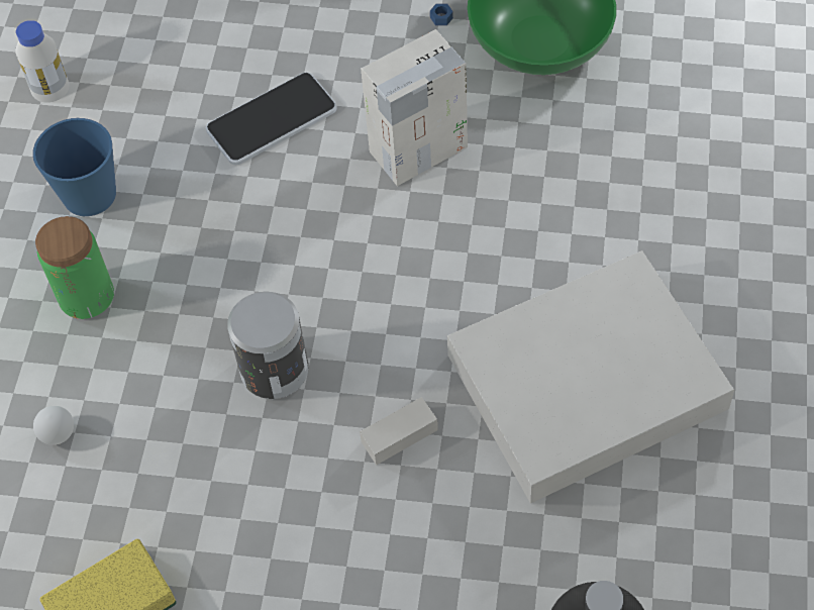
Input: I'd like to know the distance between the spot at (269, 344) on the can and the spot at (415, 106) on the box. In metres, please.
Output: 0.33 m
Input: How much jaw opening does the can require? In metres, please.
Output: 0.07 m
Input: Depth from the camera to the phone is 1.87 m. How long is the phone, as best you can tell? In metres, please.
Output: 0.15 m
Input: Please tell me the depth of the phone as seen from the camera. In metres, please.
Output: 1.87 m
